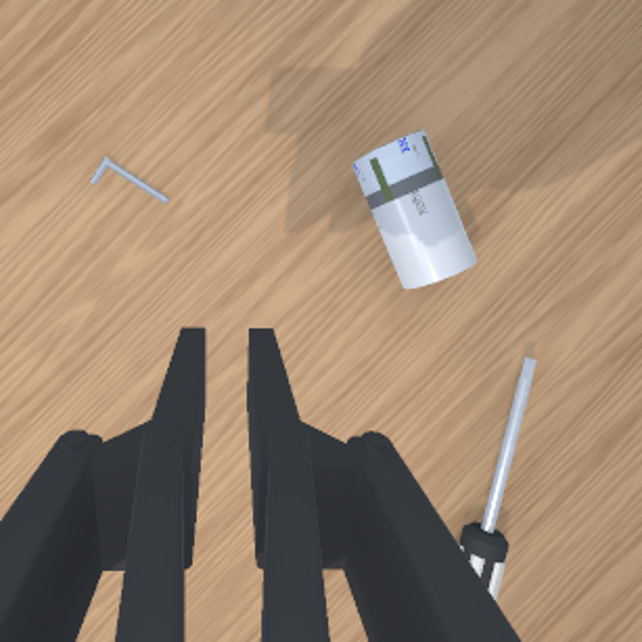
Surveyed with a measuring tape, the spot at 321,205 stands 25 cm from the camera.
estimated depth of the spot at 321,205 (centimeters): 25
